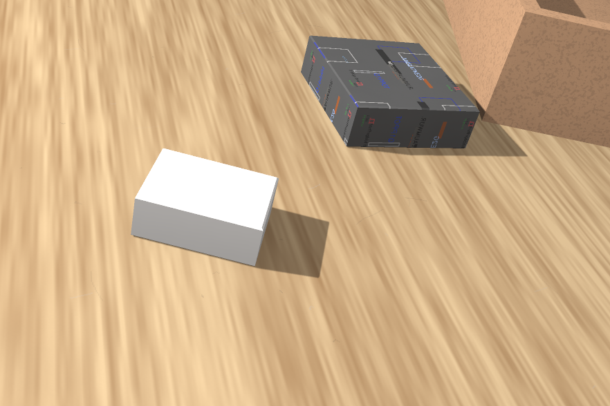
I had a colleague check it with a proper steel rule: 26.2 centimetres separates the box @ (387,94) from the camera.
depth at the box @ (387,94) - 26.2 centimetres
